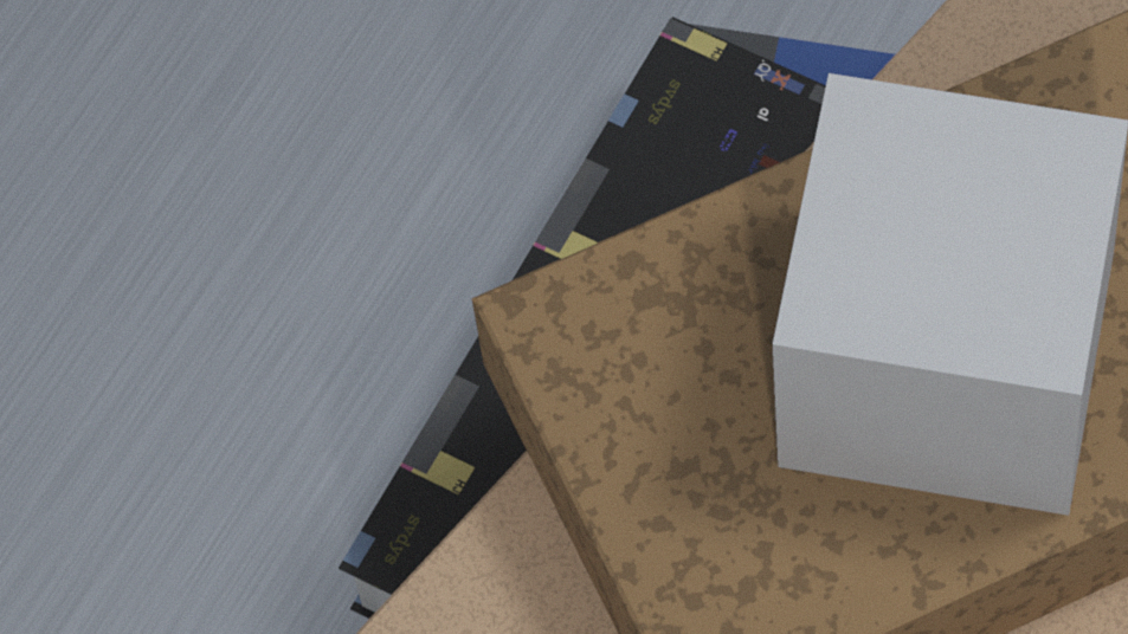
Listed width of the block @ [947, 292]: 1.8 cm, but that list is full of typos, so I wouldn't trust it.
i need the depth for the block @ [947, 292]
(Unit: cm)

74.6

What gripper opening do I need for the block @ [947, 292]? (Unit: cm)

5.4

